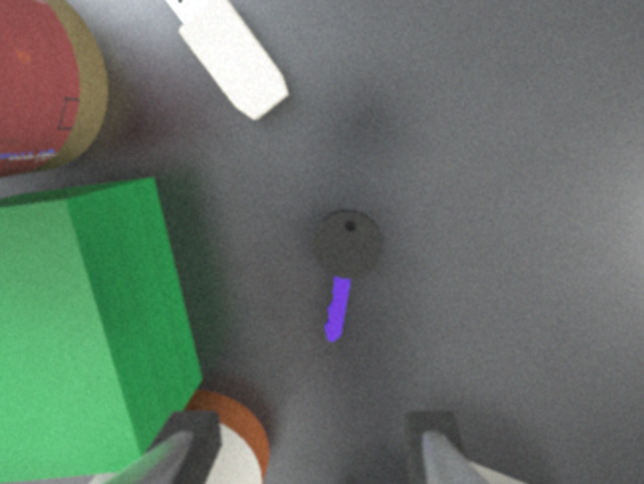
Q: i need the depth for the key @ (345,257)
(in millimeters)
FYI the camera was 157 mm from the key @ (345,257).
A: 157 mm
